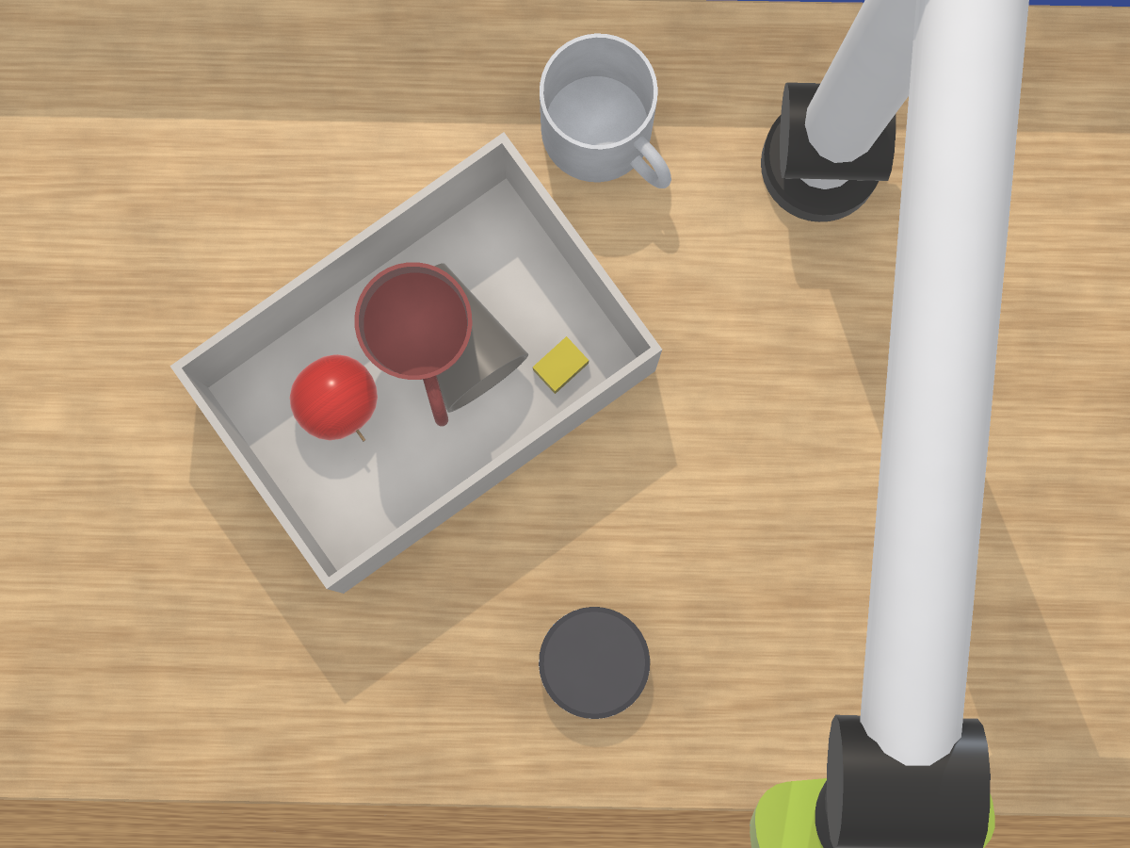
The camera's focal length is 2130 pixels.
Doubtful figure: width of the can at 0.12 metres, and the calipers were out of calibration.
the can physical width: 0.08 metres
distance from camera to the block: 1.66 metres
